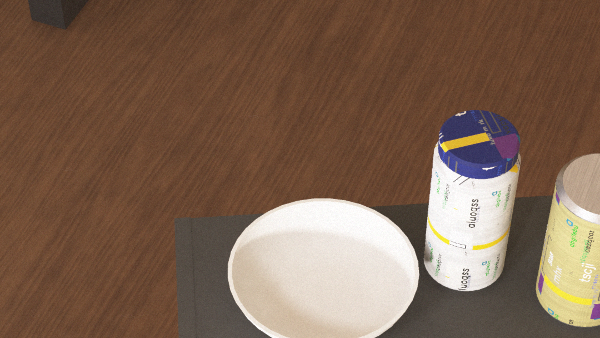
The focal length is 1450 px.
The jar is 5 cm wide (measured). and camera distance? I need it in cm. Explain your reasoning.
True span = 5.0 cm (as stated)
Edge pixels: (429, 196), (513, 204)
Apparent span = sqrt((513 - 429)^2 + (204 - 196)^2) = 84 px
Depth = focal length * true span / apparent span = 1450 * 5.0 / 84 = 86.3 cm
